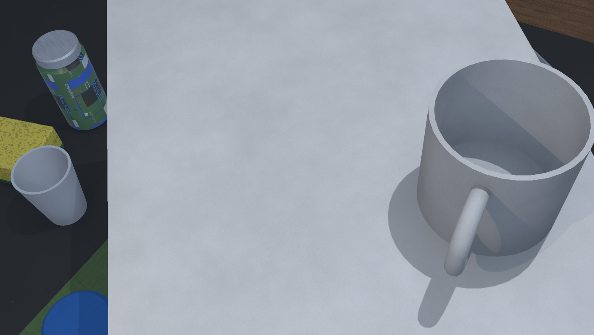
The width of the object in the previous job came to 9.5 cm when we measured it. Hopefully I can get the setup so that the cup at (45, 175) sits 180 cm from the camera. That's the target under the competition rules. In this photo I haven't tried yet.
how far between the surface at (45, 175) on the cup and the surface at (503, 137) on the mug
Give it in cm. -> Roughly 56.1 cm.
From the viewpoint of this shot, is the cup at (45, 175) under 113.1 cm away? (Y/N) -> Y.
